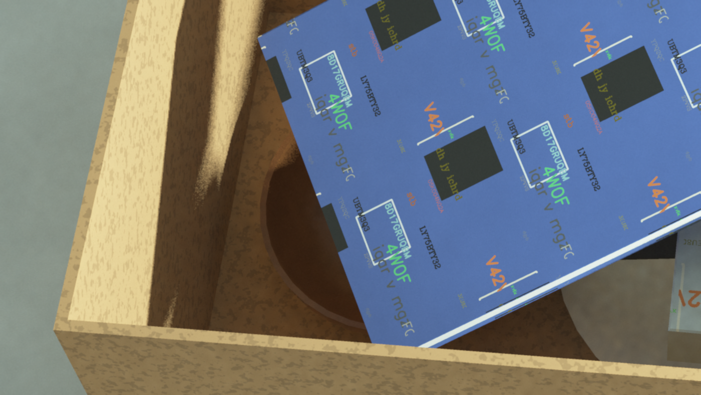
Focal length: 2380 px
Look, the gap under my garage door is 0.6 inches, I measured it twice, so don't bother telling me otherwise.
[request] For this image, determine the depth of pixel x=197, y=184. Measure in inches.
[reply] 44.7 inches
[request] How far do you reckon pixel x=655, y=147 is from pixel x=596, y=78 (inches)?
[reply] 1.6 inches
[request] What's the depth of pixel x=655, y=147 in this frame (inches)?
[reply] 38.2 inches
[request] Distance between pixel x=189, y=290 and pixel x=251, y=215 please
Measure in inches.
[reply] 3.4 inches
